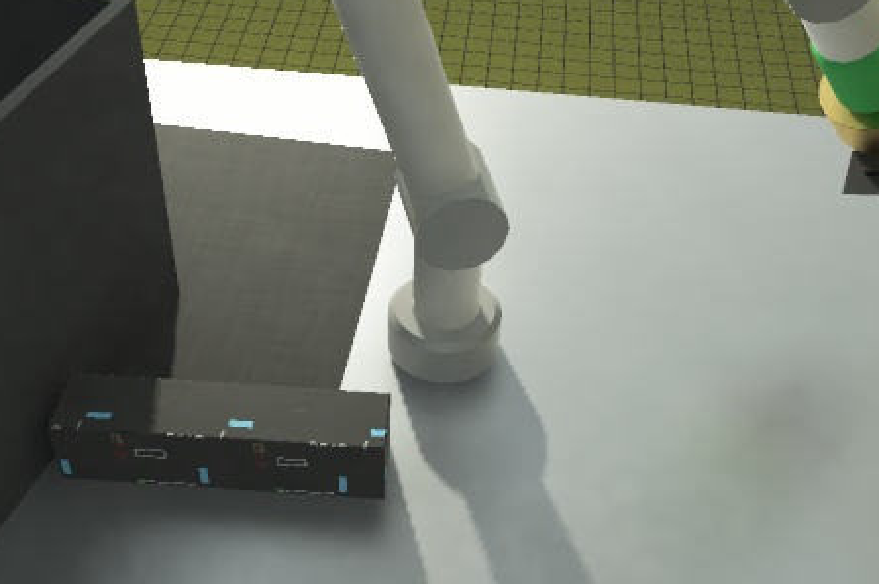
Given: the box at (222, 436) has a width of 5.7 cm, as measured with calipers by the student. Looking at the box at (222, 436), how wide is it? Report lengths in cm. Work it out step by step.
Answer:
True size = 5.7 cm (from the question)
No estimate is needed, so the answer is 5.7 cm.
